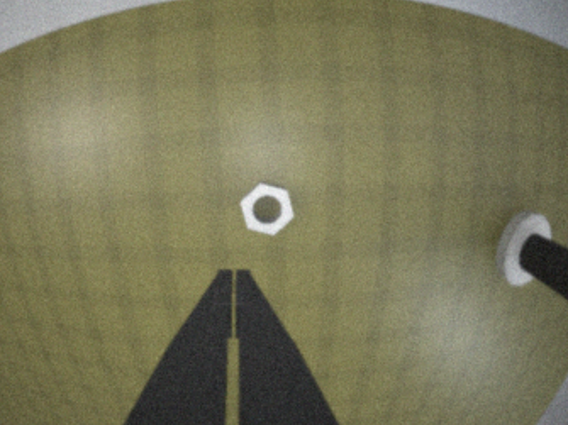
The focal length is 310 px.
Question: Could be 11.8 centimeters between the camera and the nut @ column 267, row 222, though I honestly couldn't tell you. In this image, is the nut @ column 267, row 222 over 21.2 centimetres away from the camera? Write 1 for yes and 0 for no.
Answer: 1

